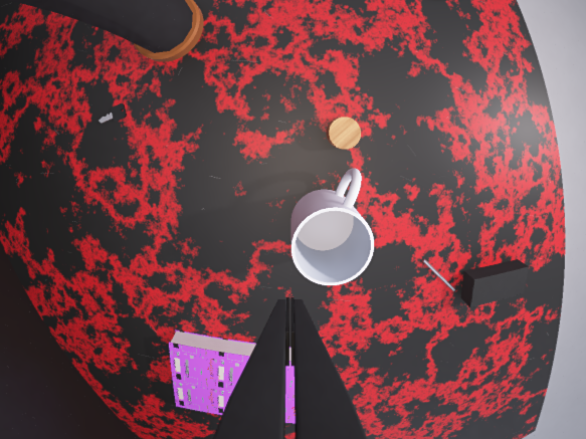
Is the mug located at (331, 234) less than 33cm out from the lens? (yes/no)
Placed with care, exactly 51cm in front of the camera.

no

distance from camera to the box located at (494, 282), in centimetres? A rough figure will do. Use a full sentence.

The box located at (494, 282) sits 50cm from the camera.

